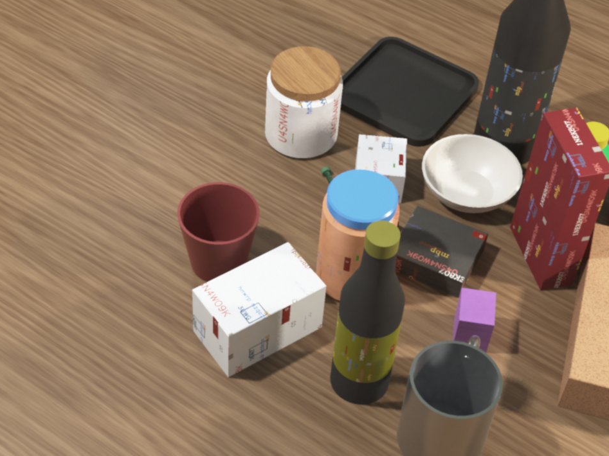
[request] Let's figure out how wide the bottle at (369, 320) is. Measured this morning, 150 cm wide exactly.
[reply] It looks closer to 5.8 cm, so I'd double-check that 150 cm.
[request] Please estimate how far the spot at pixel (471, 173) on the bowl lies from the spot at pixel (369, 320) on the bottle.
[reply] 37.4 cm
